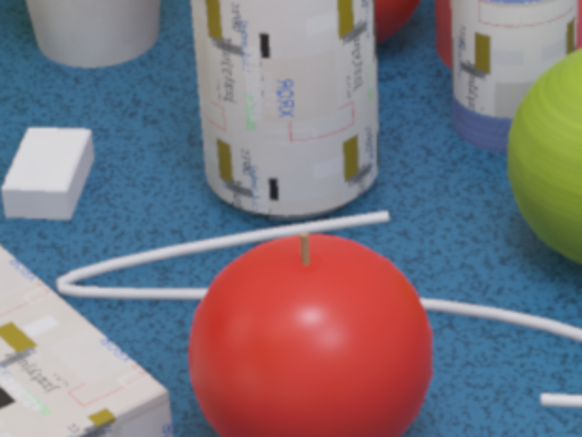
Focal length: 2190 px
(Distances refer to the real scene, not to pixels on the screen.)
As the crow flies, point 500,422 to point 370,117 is 13.5 cm.
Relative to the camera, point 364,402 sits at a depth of 61.8 cm.
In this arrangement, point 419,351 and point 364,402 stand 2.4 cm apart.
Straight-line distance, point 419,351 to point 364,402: 2.4 cm.
